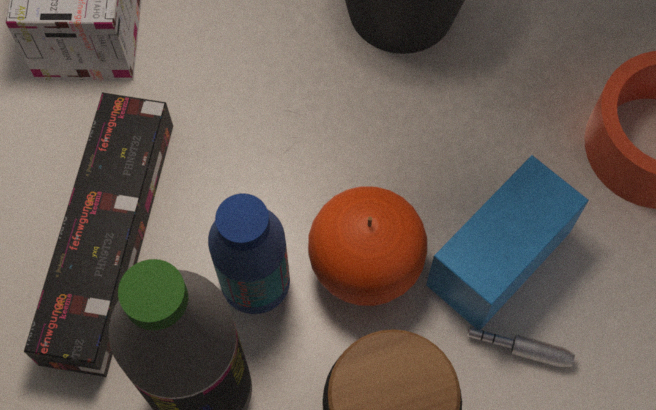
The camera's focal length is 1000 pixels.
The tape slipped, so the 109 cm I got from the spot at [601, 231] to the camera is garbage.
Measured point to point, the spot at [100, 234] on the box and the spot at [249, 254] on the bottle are 11.8 cm apart.
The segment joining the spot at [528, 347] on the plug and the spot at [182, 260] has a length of 23.2 cm.
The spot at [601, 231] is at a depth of 67.4 cm.
